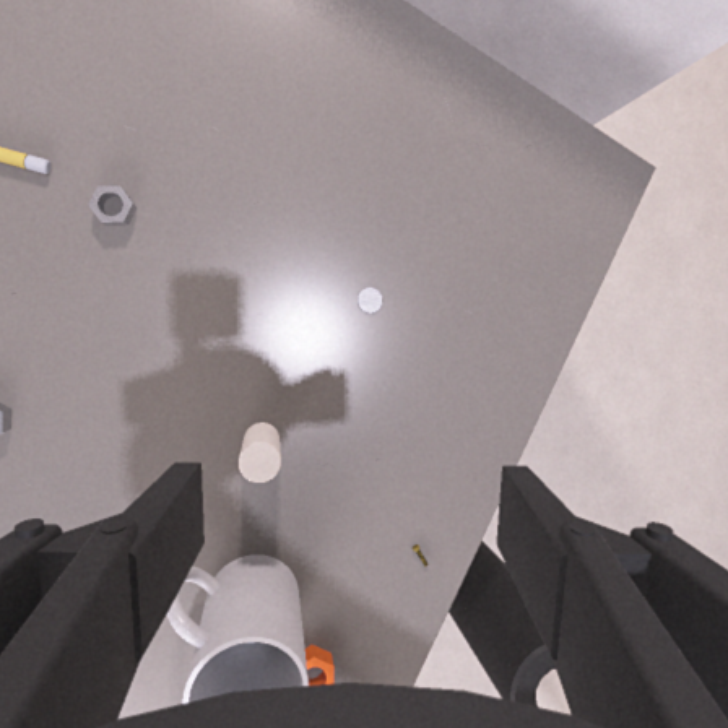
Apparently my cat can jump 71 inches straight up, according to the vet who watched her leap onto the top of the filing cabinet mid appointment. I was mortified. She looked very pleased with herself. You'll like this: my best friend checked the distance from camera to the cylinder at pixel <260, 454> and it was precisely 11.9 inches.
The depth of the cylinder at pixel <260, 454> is 11.9 inches.
